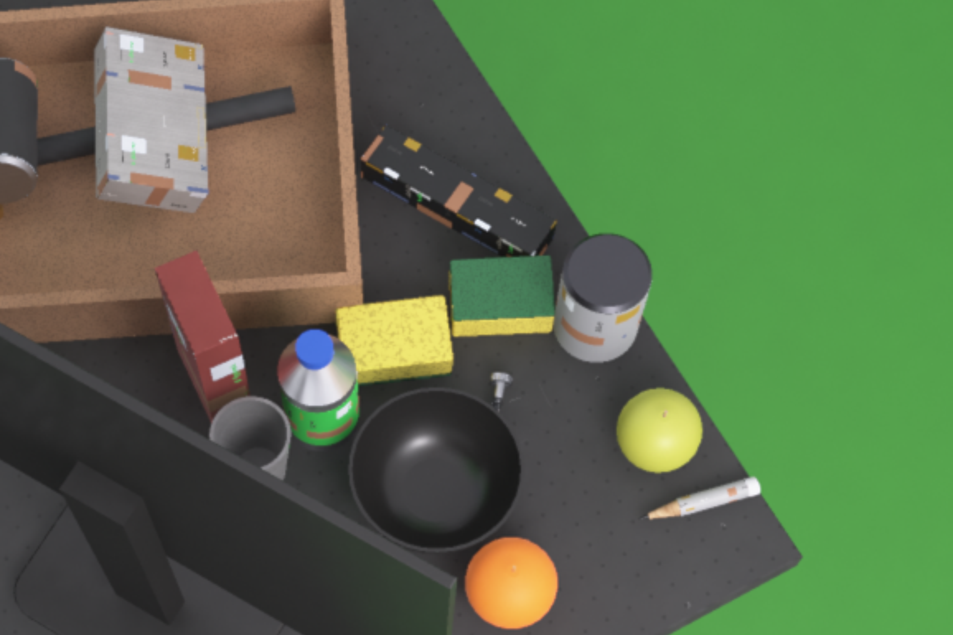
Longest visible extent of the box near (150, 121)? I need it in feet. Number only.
0.5

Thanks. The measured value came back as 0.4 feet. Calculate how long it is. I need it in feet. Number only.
0.4

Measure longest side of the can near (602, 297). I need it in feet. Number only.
0.3

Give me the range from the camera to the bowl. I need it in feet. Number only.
3.9

